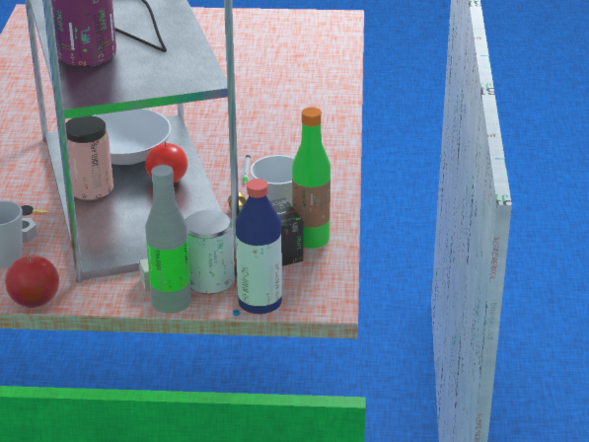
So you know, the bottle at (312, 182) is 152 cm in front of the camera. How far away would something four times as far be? Going by the figure you gave, it's 608 cm.
